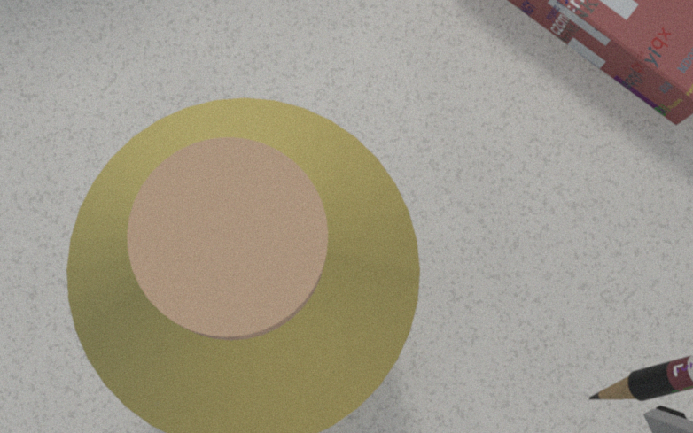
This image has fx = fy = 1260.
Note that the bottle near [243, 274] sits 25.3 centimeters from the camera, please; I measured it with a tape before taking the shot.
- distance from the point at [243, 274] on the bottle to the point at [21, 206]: 26.4 centimeters
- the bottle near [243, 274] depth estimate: 25.3 centimeters
